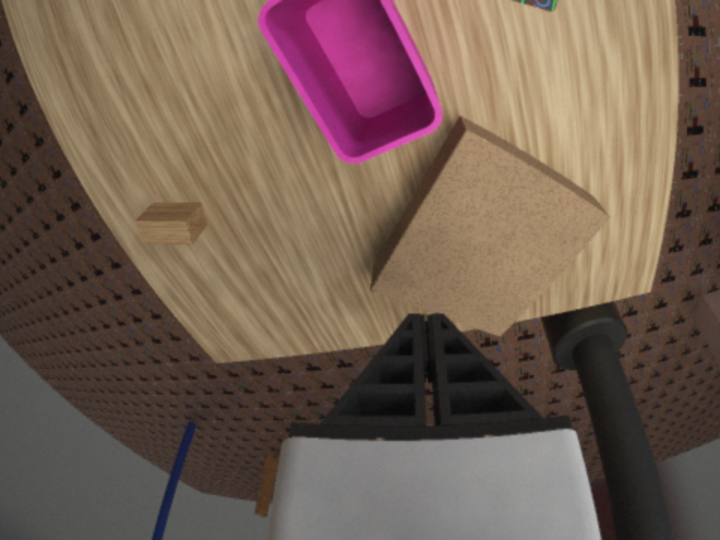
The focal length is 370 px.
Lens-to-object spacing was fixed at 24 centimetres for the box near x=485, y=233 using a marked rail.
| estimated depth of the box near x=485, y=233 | 24 centimetres |
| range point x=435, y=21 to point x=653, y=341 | 209 centimetres |
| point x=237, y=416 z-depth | 241 centimetres |
